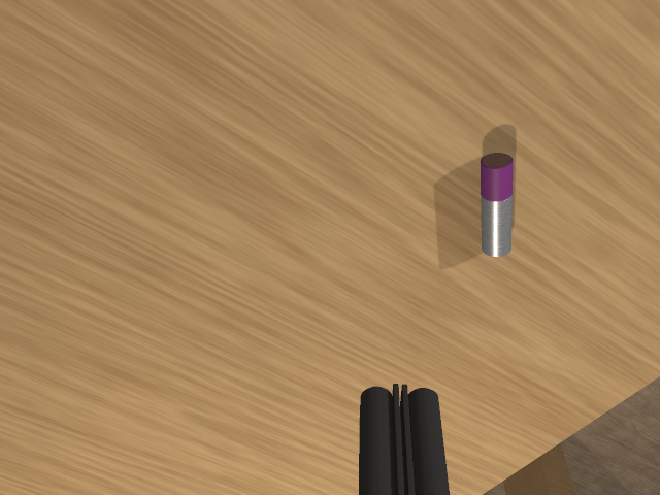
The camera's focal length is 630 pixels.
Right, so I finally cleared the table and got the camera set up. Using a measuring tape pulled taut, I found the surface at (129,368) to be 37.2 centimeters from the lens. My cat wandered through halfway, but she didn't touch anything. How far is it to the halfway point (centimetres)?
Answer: 18.6
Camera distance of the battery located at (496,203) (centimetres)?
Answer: 28
